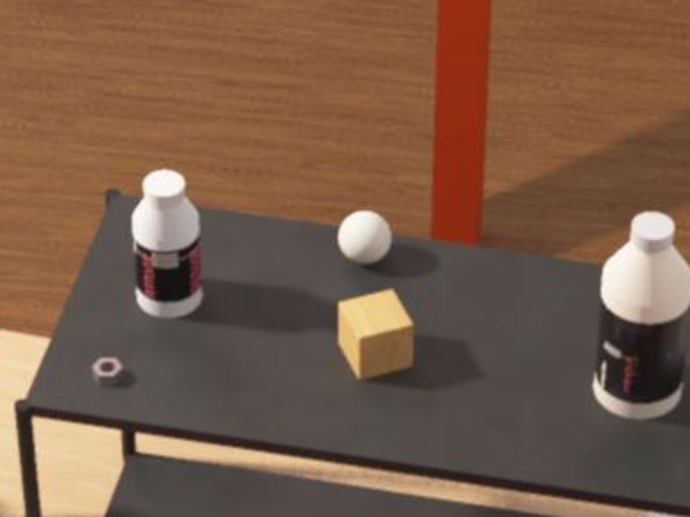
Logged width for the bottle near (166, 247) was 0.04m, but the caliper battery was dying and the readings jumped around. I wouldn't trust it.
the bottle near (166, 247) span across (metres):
0.05
